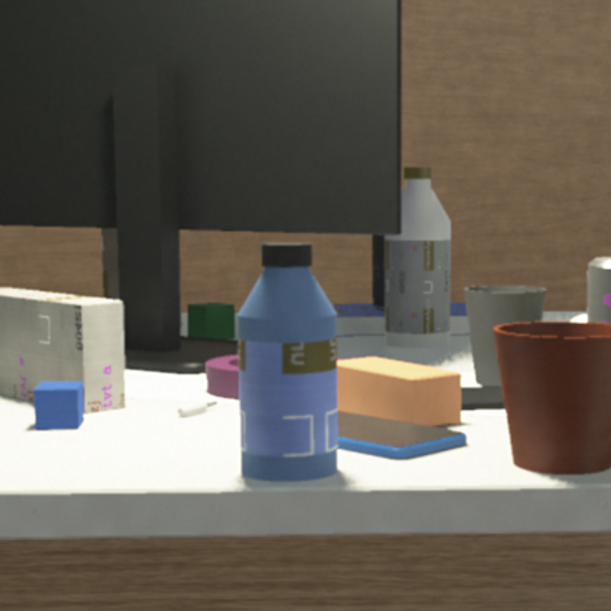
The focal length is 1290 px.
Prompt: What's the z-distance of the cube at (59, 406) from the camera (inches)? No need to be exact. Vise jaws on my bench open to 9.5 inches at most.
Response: 36 inches

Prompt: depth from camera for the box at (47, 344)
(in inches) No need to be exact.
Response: 39 inches

